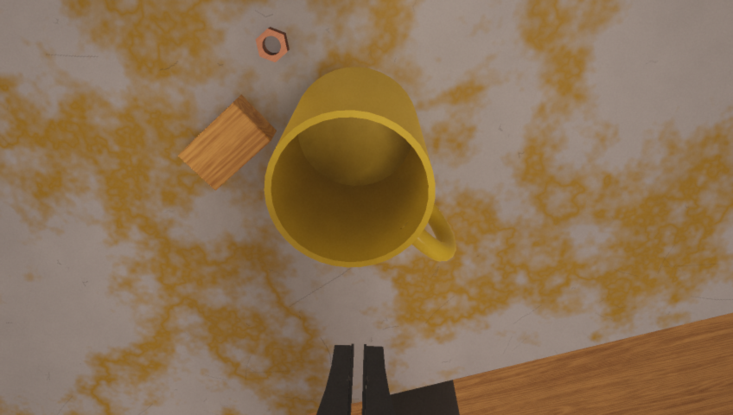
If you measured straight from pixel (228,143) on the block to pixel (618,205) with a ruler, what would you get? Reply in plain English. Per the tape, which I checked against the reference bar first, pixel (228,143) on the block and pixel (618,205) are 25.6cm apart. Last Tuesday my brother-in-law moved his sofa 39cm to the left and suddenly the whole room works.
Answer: 25.6cm
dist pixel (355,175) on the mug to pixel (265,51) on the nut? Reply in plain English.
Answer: 9.3cm
